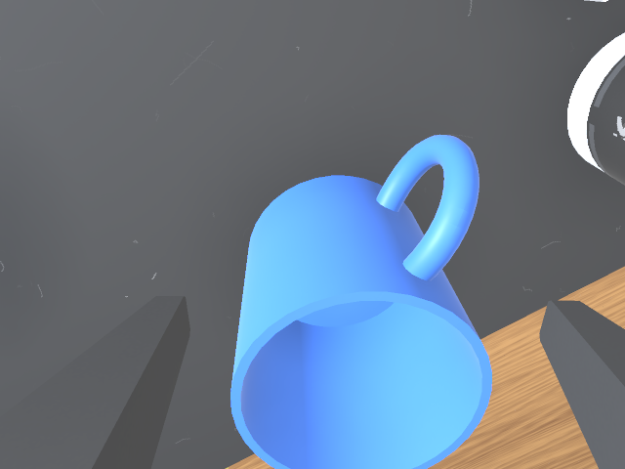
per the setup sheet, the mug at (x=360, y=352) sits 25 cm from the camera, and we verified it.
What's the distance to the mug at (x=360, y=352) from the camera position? 25 cm.
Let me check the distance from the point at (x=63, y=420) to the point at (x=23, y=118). Approx. 17 cm.
